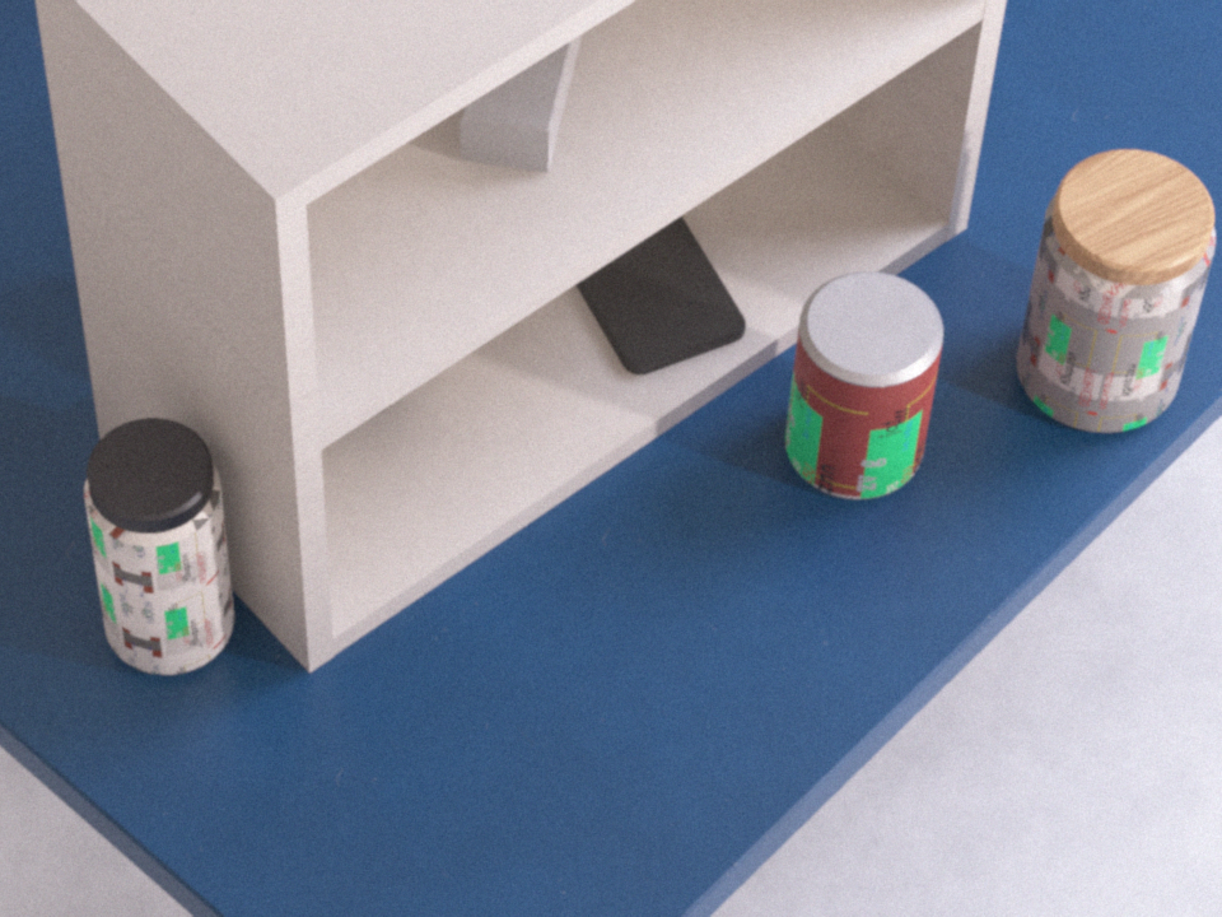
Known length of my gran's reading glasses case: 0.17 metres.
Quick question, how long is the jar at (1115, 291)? 0.16 metres
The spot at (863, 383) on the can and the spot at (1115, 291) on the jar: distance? 0.14 metres
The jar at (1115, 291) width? 0.09 metres
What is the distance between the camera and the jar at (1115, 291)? 1.86 metres
